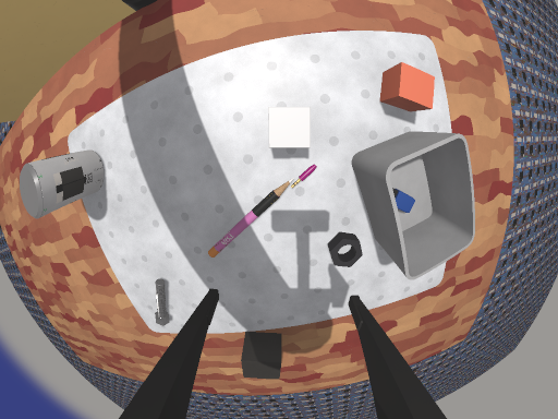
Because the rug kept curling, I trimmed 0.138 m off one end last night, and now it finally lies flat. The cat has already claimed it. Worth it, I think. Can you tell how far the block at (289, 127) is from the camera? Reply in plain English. 0.192 m.
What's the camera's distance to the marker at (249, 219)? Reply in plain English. Its depth is about 0.251 m.
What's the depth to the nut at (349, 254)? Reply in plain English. The depth is 0.27 m.
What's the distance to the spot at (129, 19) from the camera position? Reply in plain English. That's 0.17 m.
